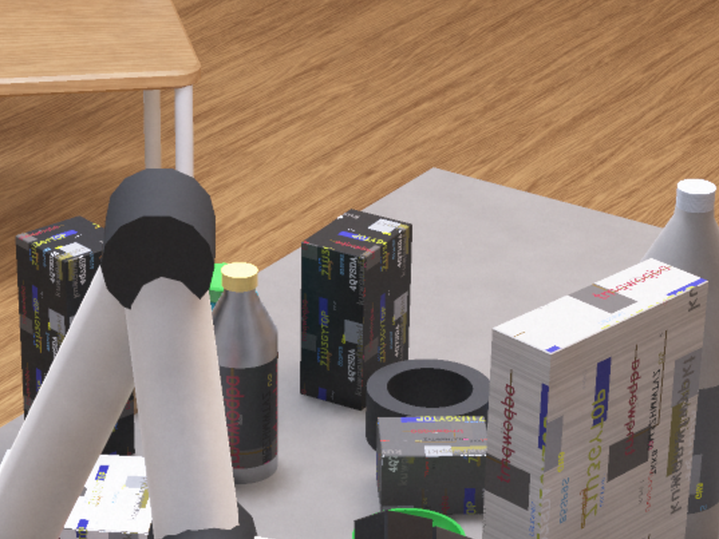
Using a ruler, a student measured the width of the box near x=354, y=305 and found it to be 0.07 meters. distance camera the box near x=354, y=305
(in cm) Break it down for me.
Real span ≈ 7.0 cm (your figure)
Endpoints: (302, 308), (409, 310)
Span in the image = √((409 − 302)² + (310 − 308)²) = 107 px
Focal length ≈ 2480 px
Distance = focal length × real span / span in the image = 2480 × 7.0 / 107 = 162.2 cm
